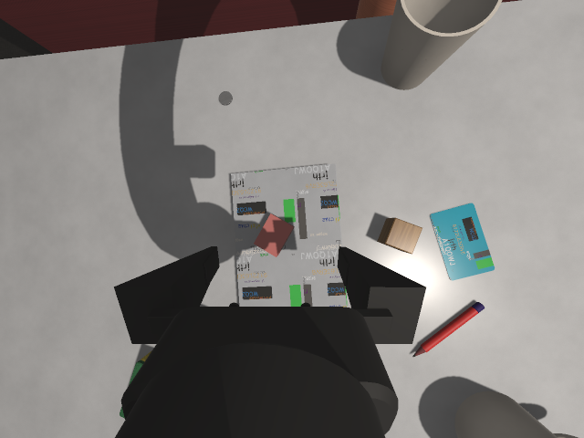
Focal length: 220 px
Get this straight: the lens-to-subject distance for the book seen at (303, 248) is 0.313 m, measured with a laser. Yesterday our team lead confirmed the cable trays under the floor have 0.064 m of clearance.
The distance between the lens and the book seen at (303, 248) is 0.313 m.
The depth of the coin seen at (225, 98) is 0.352 m.
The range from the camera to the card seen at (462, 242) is 0.314 m.
